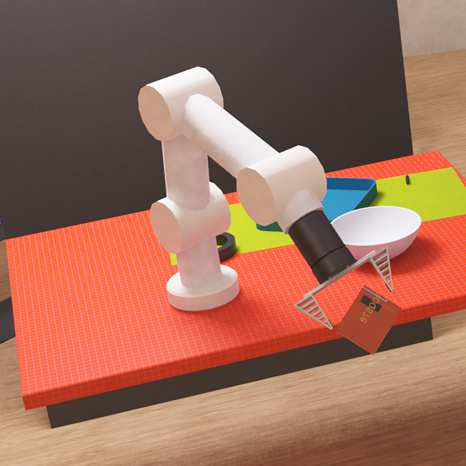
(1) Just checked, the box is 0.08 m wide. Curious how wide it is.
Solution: 0.08 m
